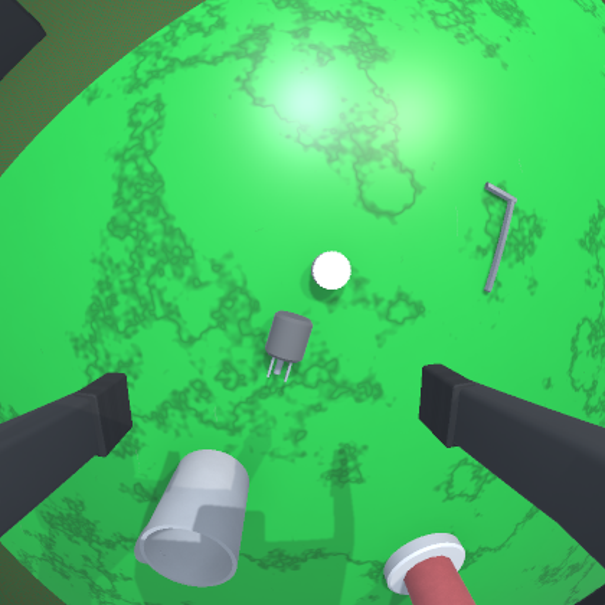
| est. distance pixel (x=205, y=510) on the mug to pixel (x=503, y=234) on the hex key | 12.2in |
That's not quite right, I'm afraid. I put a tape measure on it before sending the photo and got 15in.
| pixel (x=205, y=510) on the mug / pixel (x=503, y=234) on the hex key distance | 15in |
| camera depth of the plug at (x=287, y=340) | 11.3in |
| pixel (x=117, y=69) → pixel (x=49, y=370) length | 13.7in |
